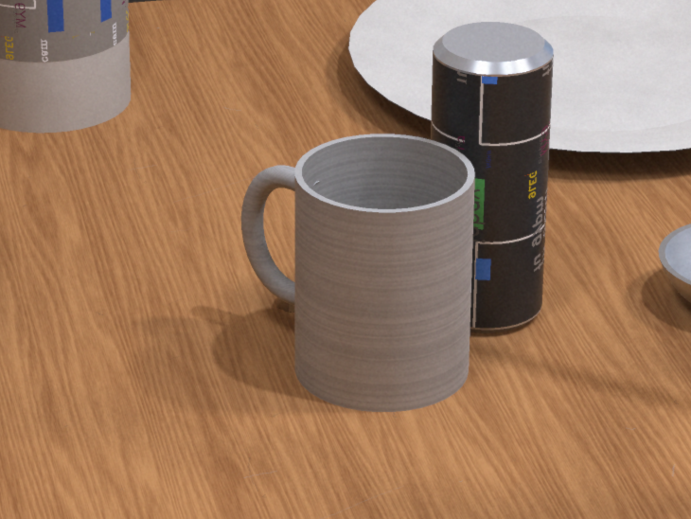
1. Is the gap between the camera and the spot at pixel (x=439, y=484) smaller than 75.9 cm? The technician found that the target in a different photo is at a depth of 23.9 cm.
no
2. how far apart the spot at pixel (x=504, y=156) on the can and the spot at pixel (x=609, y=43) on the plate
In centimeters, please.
34.8 cm
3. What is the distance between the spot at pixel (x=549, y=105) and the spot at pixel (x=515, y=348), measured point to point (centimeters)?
11.2 cm
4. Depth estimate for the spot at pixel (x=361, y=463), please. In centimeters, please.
119.9 cm
